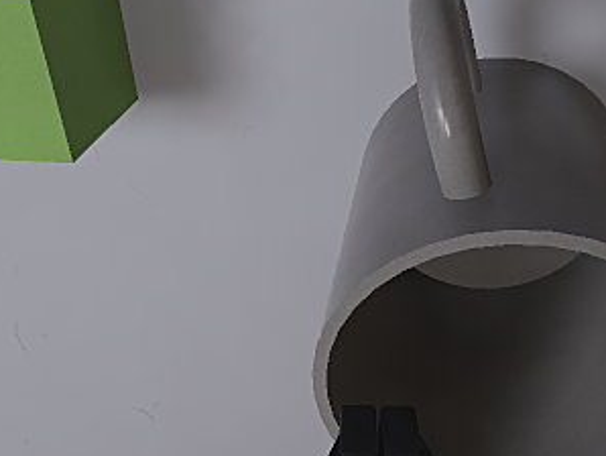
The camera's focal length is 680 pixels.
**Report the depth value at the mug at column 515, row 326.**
8.4 inches

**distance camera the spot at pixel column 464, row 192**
5.1 inches

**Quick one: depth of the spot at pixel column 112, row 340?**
11.3 inches

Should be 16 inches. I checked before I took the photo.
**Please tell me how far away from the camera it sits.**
16 inches

